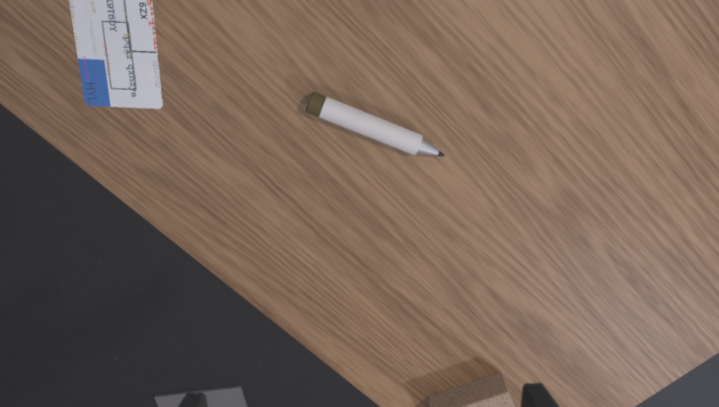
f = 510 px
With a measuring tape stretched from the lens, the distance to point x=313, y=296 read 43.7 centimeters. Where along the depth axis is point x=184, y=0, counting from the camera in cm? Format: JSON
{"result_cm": 35.2}
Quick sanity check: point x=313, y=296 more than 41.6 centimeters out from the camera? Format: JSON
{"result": true}
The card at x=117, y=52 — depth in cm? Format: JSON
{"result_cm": 36.5}
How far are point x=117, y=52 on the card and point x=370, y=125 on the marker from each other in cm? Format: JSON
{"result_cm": 18.8}
